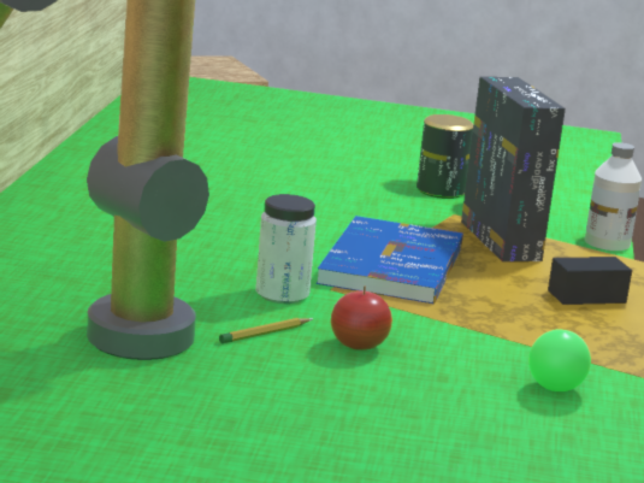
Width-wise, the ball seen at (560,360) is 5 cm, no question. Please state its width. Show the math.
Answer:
Actual size = 5.0 cm, as given
There's nothing to calculate: the width is 5.0 cm.
